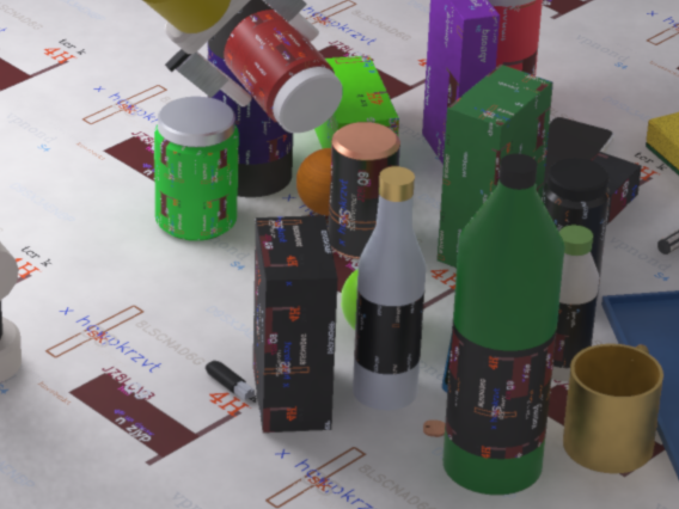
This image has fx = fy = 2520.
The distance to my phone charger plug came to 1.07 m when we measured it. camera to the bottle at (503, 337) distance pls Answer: 2.08 m
